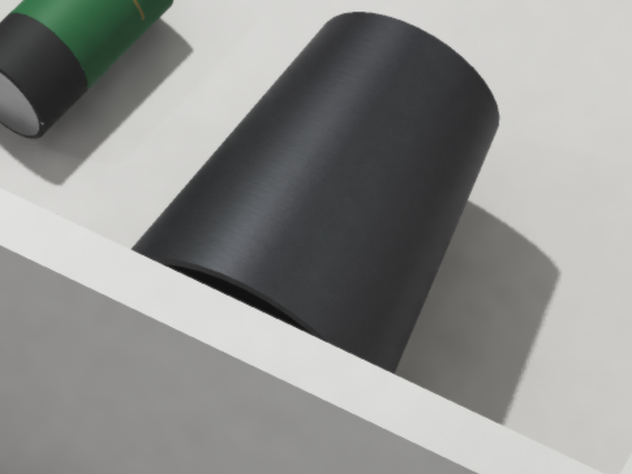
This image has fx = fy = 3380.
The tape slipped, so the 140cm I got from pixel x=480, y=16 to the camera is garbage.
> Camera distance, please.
104.7cm.
